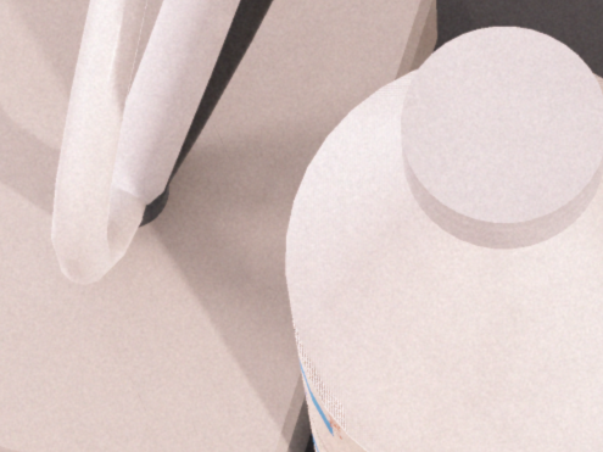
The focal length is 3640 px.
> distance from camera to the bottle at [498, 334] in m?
0.556
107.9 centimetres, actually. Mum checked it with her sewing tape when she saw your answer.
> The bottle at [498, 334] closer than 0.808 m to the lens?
No.
